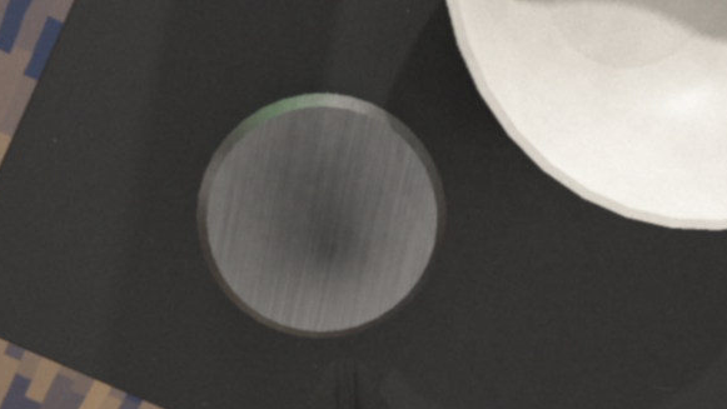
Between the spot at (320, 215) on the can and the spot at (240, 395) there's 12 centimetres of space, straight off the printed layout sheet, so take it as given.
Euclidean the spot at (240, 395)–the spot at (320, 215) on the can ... 12 centimetres.
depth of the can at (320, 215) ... 25.8 centimetres.
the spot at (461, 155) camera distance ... 30.3 centimetres.
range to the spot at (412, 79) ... 29.5 centimetres.
